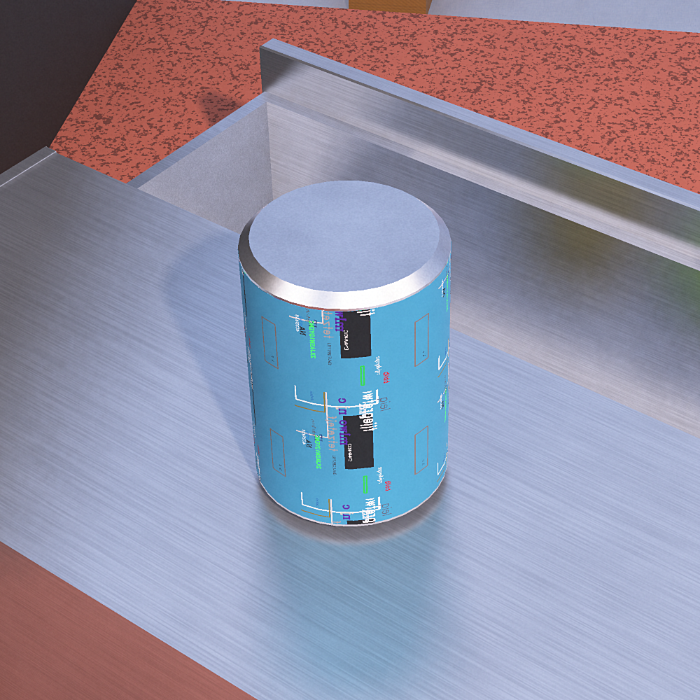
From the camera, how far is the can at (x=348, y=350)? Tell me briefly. Roughly 22.2 in.
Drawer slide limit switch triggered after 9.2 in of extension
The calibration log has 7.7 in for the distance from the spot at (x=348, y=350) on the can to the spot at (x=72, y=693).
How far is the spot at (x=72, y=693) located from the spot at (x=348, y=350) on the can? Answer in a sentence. I get 7.7 in.
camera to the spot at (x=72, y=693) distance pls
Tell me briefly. 25.9 in from the camera.
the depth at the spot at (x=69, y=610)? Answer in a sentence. The depth is 24.4 in.
